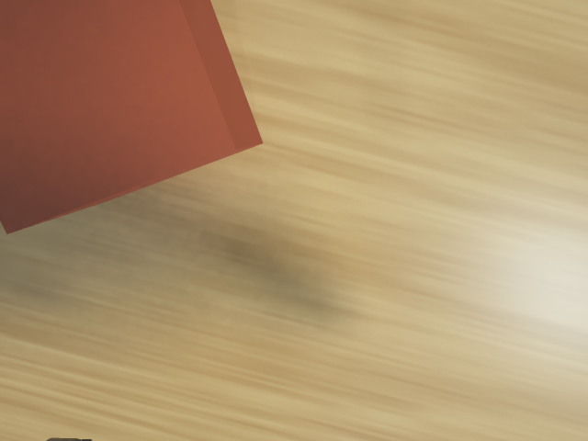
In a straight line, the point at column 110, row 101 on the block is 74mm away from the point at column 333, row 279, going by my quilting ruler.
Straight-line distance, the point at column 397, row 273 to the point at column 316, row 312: 26mm.
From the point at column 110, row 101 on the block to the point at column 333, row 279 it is 74mm.
